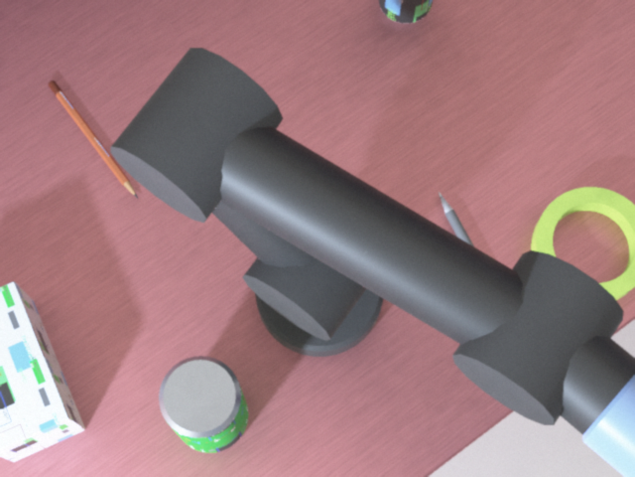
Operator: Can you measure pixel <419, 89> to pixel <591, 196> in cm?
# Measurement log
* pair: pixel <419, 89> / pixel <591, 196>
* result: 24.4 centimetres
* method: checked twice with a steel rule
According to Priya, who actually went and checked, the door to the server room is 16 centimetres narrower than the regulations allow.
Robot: Straight line: 24.4 cm.
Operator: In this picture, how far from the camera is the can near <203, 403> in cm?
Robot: That's 124.3 cm.
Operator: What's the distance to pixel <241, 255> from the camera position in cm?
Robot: That's 144.3 cm.
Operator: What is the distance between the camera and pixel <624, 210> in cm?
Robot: The depth is 142.8 cm.
